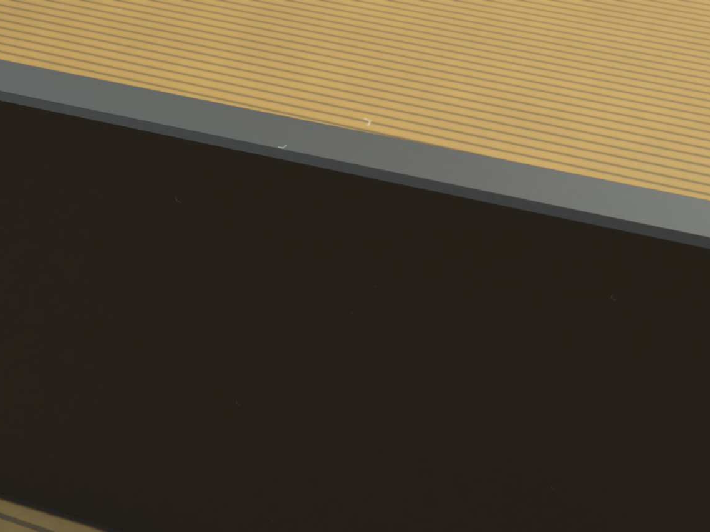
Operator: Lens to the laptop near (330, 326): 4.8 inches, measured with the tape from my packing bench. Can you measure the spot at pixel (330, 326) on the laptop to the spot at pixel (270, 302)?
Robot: 0.3 inches
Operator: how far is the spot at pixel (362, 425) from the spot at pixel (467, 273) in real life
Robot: 1.8 inches
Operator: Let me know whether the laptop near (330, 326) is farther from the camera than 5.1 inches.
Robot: No
